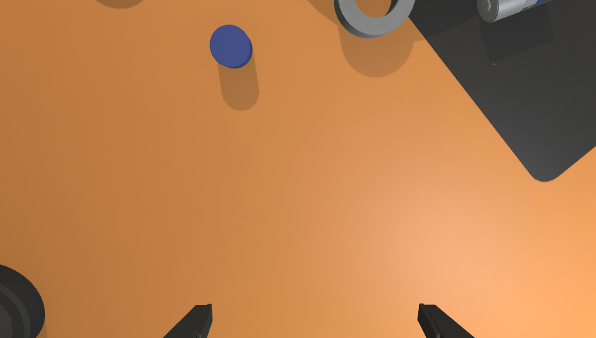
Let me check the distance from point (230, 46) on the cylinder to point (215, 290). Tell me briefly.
20.7 cm or so.
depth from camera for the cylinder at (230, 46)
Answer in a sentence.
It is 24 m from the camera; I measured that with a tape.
Roughly 23.9 cm. The 24 m figure must have the wrong number or unit.
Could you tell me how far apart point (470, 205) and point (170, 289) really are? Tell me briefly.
Around 27.5 cm, point to point.
